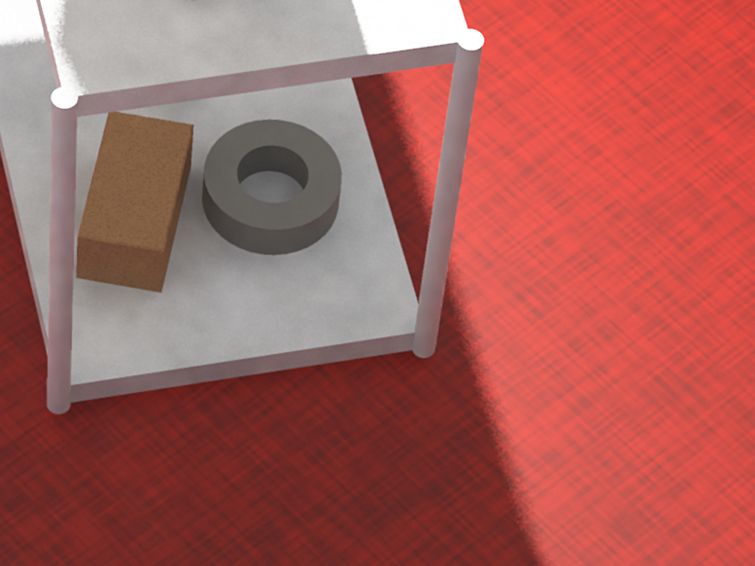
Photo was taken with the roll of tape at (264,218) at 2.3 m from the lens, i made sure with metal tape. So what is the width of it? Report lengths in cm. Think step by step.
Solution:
Depth = 230.0 cm (your figure)
Edge pixels: (203, 187), (340, 187)
Apparent size = 340 - 203 = 137 px
Focal length ≈ 3960 px
True size = depth * apparent size / focal length = 230.0 * 137 / 3960 = 8.0 cm
